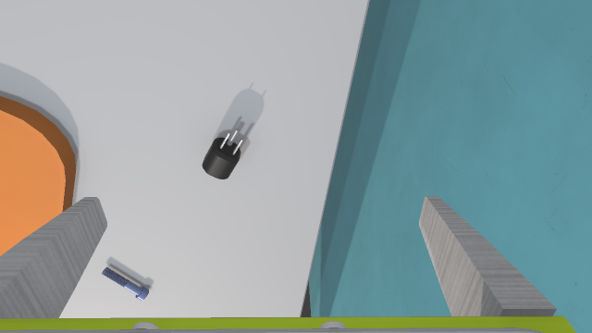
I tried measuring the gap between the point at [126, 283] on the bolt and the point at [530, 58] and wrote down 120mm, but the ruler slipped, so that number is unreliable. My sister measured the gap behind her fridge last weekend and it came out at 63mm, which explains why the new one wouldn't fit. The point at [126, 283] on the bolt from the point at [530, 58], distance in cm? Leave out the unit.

46.9

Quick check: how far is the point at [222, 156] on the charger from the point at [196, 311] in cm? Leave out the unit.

27.8

